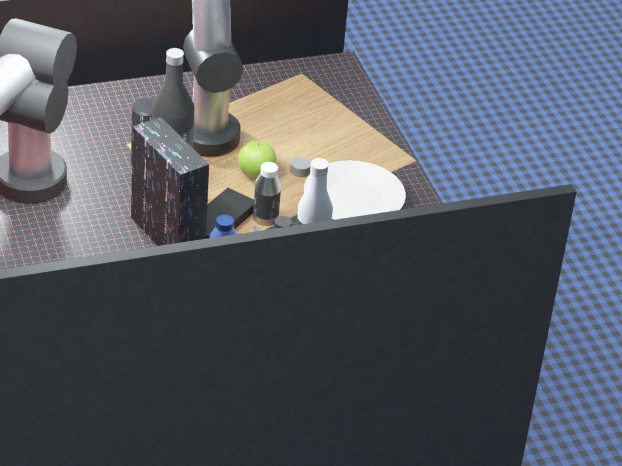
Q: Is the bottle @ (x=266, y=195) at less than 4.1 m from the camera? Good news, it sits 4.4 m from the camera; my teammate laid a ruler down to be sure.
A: no
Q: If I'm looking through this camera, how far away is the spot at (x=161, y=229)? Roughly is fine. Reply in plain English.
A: The spot at (x=161, y=229) has a depth from the camera of 4.3 m.
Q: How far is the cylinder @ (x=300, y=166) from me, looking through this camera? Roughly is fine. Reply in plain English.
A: The camera is separated from the cylinder @ (x=300, y=166) by 4.6 m.
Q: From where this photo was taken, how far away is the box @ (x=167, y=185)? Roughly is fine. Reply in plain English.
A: The depth of the box @ (x=167, y=185) is 4.2 m.
